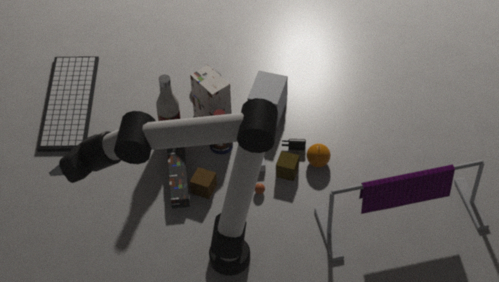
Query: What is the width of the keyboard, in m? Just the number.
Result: 0.13
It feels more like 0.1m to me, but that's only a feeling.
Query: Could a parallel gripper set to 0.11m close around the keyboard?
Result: No
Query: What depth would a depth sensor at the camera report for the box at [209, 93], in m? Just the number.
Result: 2.45
